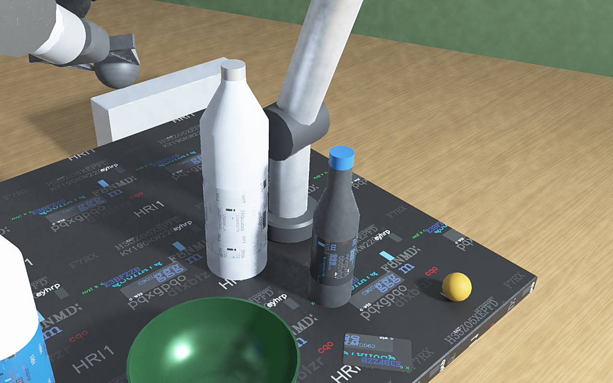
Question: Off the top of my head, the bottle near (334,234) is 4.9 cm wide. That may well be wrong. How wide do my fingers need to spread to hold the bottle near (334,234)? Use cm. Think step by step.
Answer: Distance ≈ 83.7 cm
Endpoints: (313, 225), (358, 228)
Size in pixels = √((358 − 313)² + (228 − 225)²) = 45 px
Focal length ≈ 660 px
Real size = distance × size in pixels ÷ focal length = 83.7 × 45 ÷ 660 = 5.7 cm
